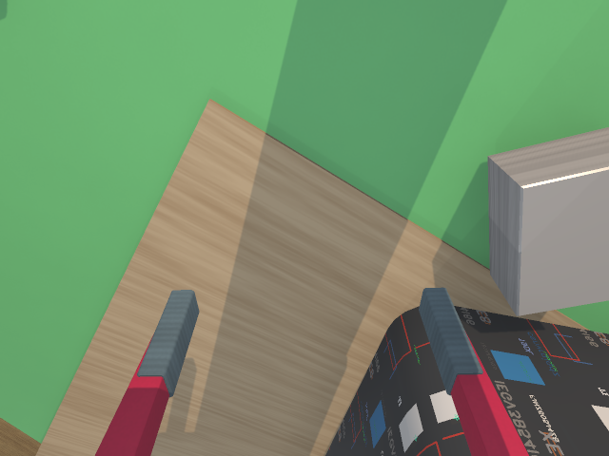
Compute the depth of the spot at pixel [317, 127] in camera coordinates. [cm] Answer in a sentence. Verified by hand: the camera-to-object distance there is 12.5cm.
That's given as 12.5cm.
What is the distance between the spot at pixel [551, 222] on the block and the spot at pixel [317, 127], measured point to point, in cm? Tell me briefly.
7.8cm
